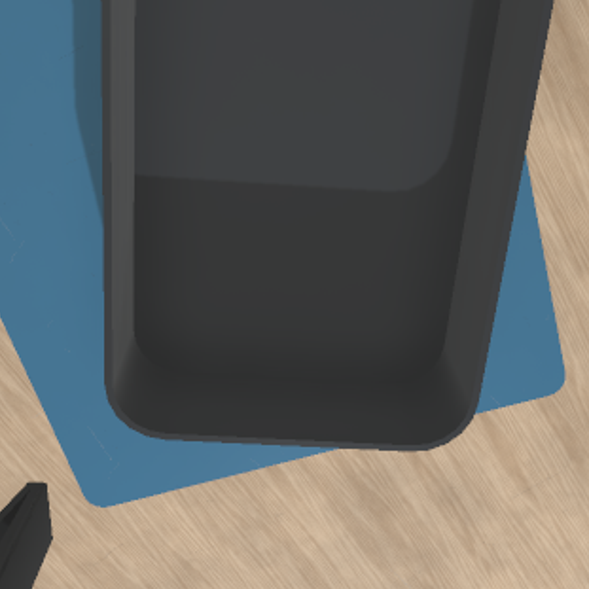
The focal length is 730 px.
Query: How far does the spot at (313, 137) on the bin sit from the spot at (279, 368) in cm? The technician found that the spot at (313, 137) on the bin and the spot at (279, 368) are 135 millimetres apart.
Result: 13.5
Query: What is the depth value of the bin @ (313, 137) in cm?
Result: 36.3
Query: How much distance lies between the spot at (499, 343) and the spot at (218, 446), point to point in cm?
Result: 17.5
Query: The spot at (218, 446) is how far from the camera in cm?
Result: 44.5
